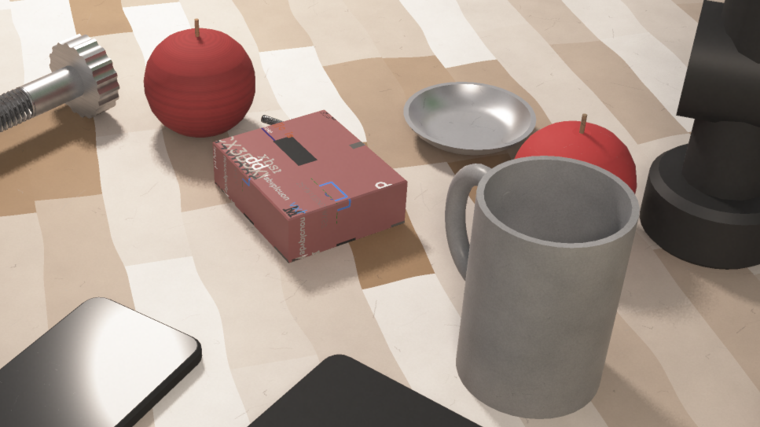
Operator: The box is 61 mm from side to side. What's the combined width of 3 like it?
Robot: That comes to 183 mm.
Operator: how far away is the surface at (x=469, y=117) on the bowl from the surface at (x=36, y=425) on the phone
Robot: As the crow flies, the surface at (x=36, y=425) on the phone to the surface at (x=469, y=117) on the bowl is 256 mm.
